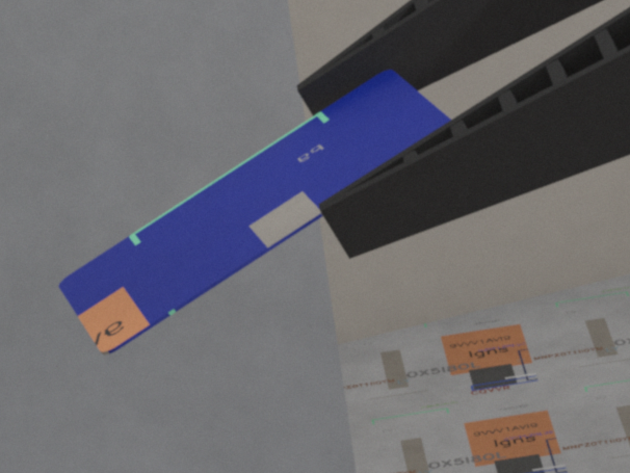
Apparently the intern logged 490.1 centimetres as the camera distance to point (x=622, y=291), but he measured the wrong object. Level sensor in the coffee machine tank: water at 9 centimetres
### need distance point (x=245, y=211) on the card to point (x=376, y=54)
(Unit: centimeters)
5.2

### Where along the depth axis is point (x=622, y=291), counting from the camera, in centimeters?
350.3

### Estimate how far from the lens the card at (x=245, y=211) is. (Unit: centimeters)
79

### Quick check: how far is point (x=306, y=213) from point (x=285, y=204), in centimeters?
1.2

